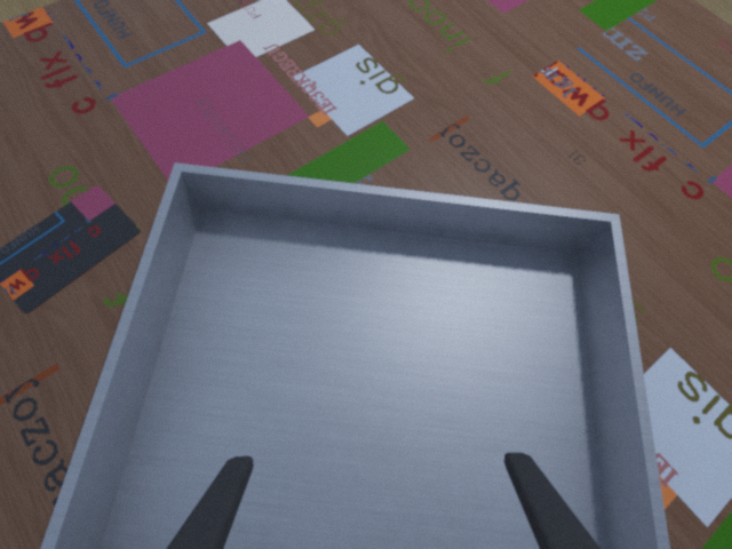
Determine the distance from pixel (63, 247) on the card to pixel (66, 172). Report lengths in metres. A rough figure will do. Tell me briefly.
Estimated: 0.06 m.
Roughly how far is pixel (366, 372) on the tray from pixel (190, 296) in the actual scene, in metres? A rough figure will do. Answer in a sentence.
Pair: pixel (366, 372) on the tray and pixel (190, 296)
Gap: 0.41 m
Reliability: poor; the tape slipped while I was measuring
It's about 0.12 m.
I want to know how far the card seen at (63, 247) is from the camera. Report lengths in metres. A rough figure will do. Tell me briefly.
Around 0.29 m.
